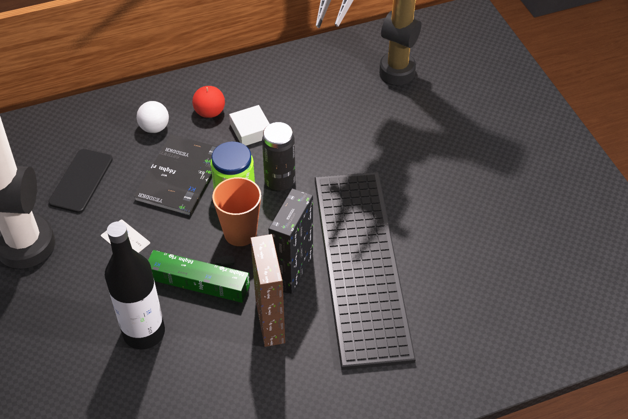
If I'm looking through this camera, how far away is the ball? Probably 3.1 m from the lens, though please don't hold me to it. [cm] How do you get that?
Actual size: about 6.5 cm
Opposite edges: (136, 117), (168, 117)
Size in pixels = 168 - 136 = 32 px
Focal length: about 950 px
Distance = focal length * actual size / size in pixels = 950 * 6.5 / 32 = 193.0 cm
